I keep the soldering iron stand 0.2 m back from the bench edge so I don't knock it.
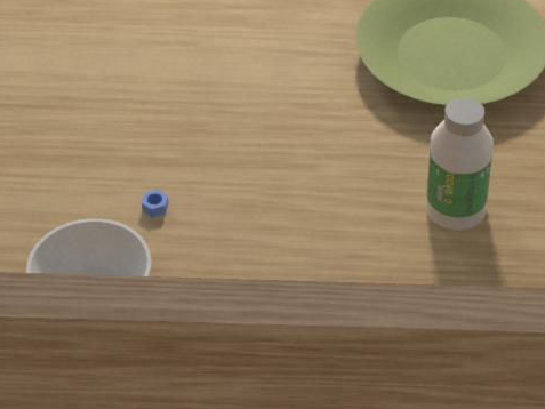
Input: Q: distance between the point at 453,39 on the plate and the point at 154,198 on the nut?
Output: 0.32 m.
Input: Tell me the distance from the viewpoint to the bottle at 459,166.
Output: 1.3 m.
